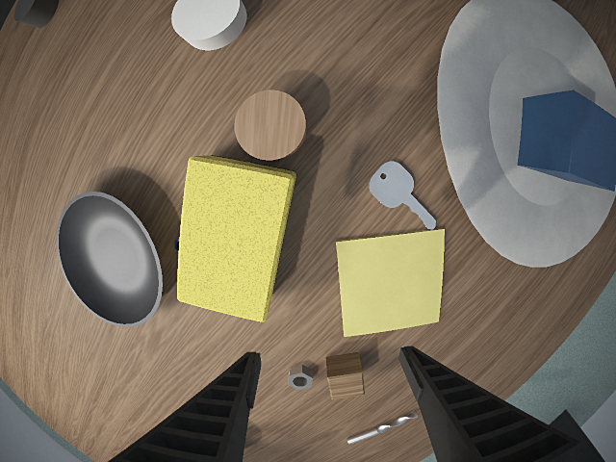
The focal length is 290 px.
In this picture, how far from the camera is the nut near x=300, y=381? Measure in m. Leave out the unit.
0.221
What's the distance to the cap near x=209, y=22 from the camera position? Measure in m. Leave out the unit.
0.133
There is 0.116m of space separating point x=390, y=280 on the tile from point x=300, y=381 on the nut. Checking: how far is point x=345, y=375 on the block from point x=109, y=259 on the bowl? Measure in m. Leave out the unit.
0.206
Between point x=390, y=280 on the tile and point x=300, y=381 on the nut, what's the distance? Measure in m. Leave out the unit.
0.116
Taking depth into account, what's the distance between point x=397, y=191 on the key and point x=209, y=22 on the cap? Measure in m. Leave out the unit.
0.16
